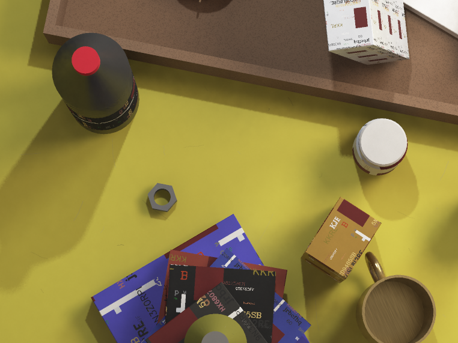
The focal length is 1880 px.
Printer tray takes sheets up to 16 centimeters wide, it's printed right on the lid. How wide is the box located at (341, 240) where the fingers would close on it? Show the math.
Distance ≈ 220.0 cm
Edge pixels: (320, 227), (361, 253)
Size in pixels = √((361 - 320)² + (253 - 227)²) = 49 px
Real size = distance · size in pixels / focal length = 220.0 · 49 / 1880 = 5.7 cm
